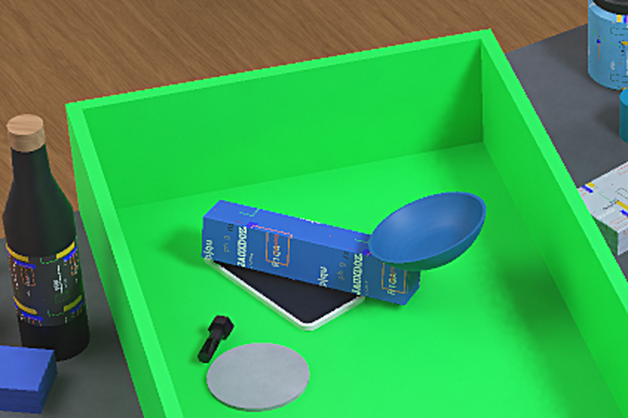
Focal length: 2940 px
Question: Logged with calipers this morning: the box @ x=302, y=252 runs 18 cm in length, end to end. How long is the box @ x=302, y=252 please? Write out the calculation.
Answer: Actual size = 18.0 cm (your figure)
Answer: 18.0 cm
